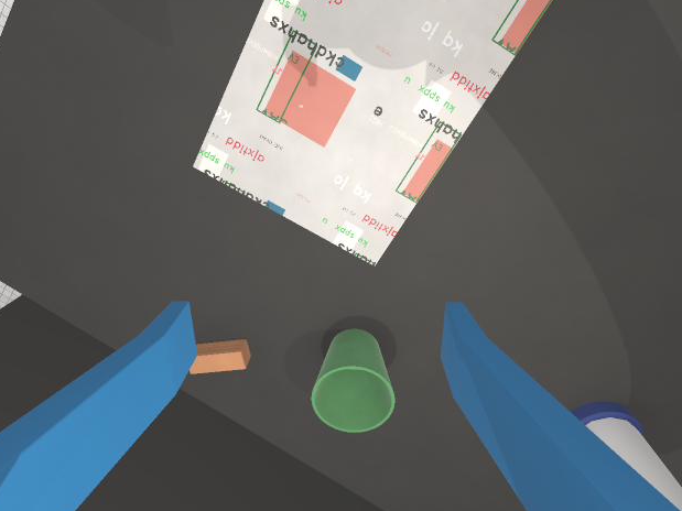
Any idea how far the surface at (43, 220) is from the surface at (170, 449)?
55.6 cm
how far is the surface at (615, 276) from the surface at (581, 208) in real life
8.8 cm
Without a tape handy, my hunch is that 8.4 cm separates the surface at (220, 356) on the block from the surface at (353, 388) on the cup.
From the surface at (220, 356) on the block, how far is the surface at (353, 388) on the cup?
15.2 cm
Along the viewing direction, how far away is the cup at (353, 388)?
48.9 cm
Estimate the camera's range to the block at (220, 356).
48.6 cm
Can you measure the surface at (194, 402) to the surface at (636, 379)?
82.2 cm
